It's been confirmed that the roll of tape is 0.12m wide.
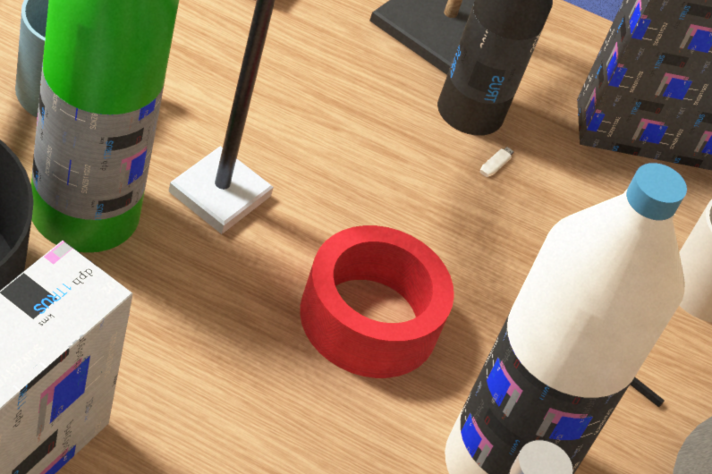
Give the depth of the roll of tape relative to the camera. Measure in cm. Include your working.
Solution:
Physical size ≈ 12.0 cm (from the question)
Edges: (310, 272), (441, 331)
Apparent size = √((441 − 310)² + (331 − 272)²) = 144 px
Focal length ≈ 1540 px
Distance = focal length × physical size / apparent size = 1540 × 12.0 / 144 = 128.3 cm
